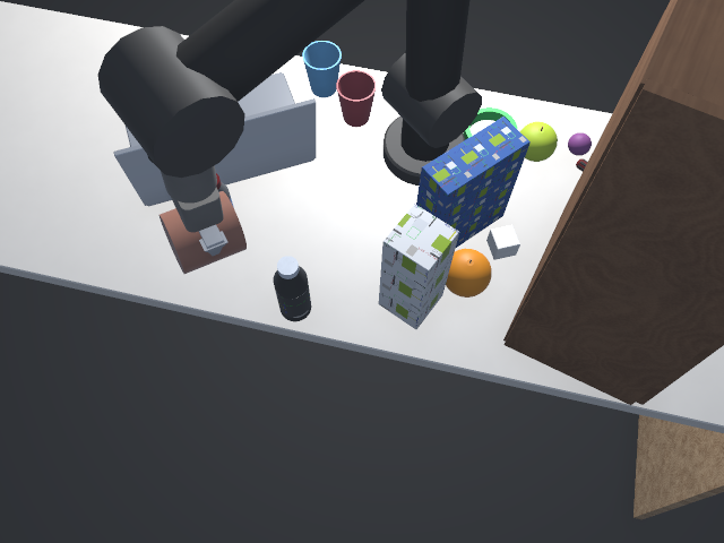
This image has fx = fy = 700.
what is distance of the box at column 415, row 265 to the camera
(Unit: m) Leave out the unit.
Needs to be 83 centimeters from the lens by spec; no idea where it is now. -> 0.913
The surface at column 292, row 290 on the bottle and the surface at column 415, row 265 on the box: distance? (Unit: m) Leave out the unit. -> 0.192
